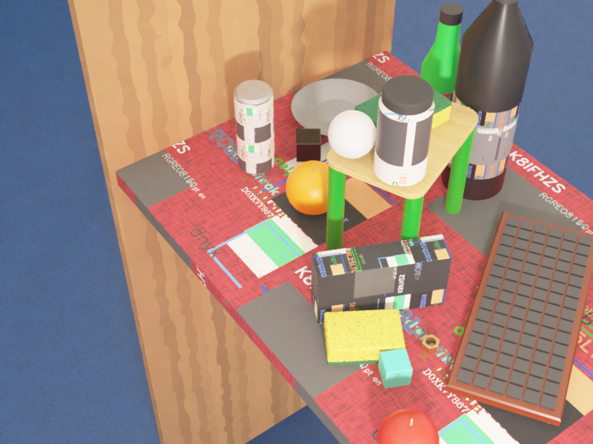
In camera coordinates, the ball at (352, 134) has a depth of 103.5 cm.
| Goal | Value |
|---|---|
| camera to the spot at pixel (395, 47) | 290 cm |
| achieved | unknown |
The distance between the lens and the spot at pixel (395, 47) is 311.4 cm.
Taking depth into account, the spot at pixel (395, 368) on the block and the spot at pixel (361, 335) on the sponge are 5.8 cm apart.
